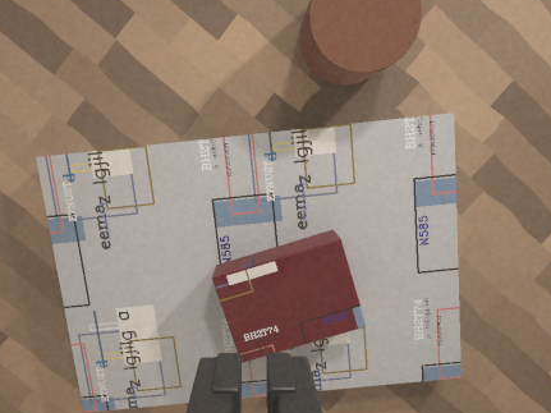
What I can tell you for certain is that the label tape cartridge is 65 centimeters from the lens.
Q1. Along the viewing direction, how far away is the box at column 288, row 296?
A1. 21.5 centimeters

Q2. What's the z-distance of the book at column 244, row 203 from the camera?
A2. 23 centimeters

